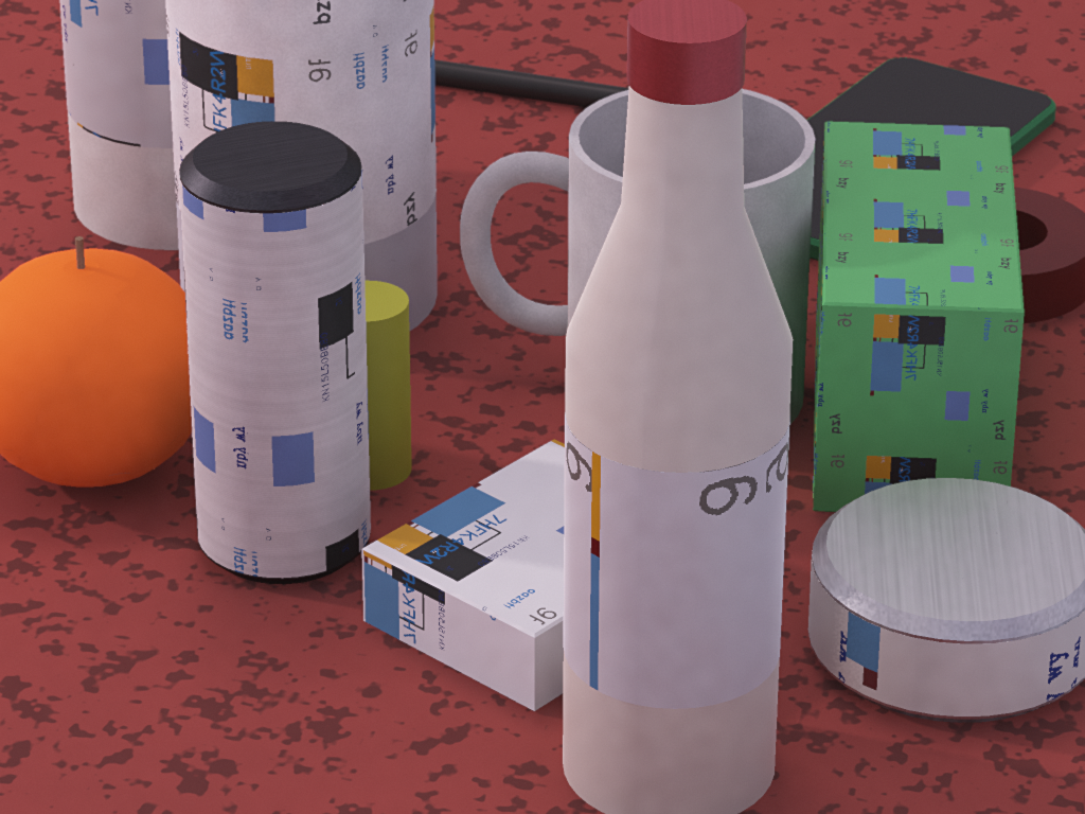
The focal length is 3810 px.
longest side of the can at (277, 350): 14 centimeters
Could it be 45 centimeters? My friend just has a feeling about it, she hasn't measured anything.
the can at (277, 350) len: 14 centimeters
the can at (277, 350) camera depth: 111 centimeters
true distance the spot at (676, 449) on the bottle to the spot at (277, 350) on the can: 17 centimeters
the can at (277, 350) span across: 5 centimeters
